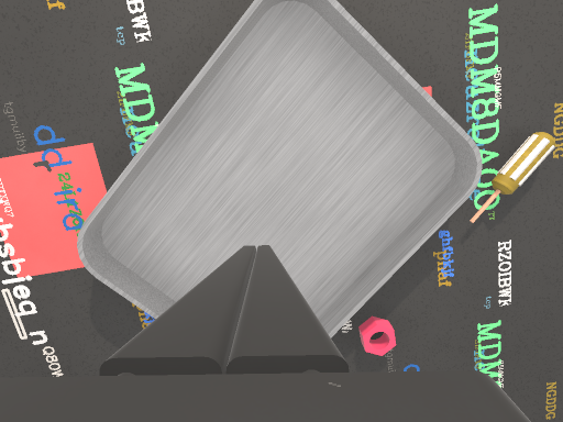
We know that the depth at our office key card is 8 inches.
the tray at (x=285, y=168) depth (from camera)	10 inches
